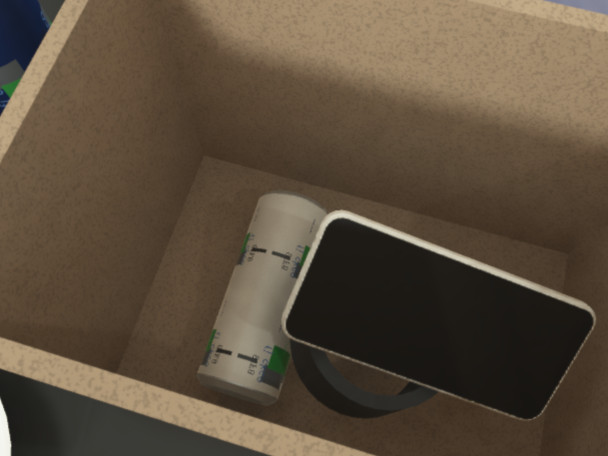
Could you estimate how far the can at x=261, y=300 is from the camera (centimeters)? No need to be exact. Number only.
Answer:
37
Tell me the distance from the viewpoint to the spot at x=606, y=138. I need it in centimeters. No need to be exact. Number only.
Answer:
30
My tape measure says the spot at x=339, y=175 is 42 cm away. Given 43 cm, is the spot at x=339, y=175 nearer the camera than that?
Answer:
Yep.
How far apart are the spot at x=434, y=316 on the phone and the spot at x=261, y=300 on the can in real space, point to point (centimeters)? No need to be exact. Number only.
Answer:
11
